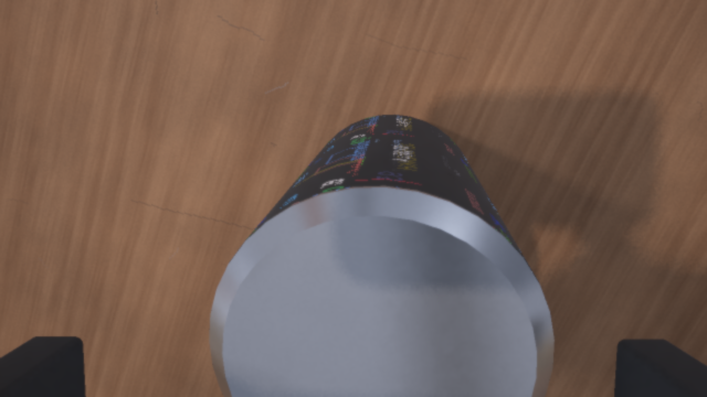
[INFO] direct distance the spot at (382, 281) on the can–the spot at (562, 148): 13.8 centimeters.
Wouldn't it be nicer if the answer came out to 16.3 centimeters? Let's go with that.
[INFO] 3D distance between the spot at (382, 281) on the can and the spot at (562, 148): 13.8 centimeters.
